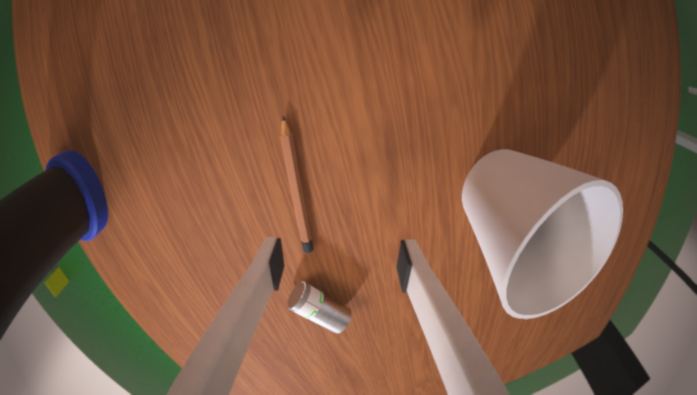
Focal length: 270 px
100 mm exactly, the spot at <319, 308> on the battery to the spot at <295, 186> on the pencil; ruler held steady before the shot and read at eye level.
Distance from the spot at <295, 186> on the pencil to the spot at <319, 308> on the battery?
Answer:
100 mm, going by the figure you gave.
